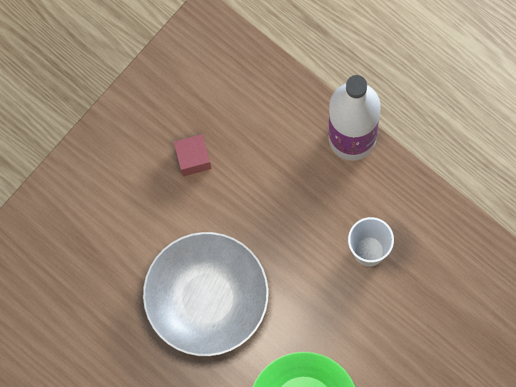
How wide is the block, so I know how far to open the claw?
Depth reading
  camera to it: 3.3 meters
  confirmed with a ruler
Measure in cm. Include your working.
Distance from the camera ~ 330.0 cm (your figure)
Endpoints: (178, 159), (206, 151)
Span in the image = sqrt((206 - 178)**2 + (159 - 151)**2) = 29 px
Focal length ~ 1720 px
Real span = distance from the camera * span in the image / focal length = 330.0 * 29 / 1720 = 5.6 cm
